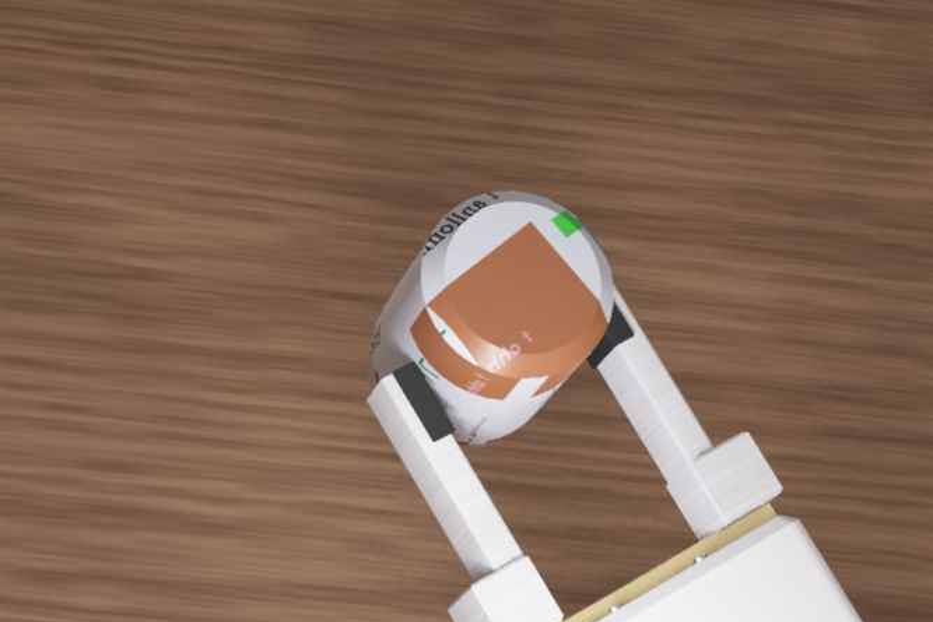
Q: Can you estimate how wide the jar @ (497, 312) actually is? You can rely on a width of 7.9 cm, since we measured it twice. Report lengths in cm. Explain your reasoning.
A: True size ~ 7.9 cm, as given
No estimate is needed, so the answer is 7.9 cm.
